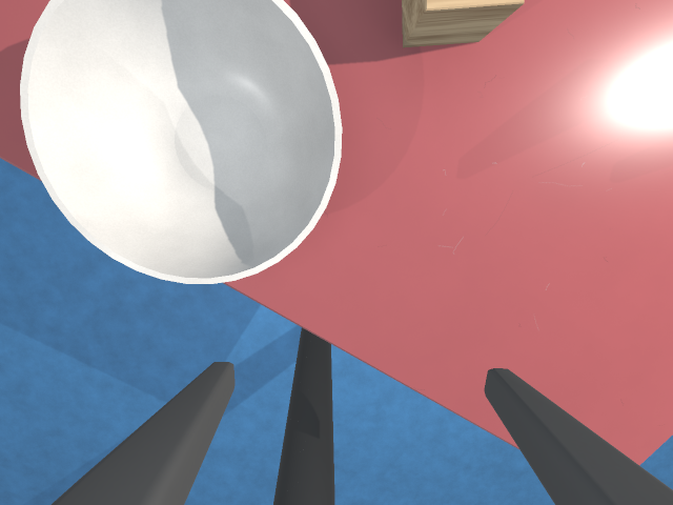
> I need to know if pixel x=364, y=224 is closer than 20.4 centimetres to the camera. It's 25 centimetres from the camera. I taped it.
no
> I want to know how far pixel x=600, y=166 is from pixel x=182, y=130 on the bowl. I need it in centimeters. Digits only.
31.8
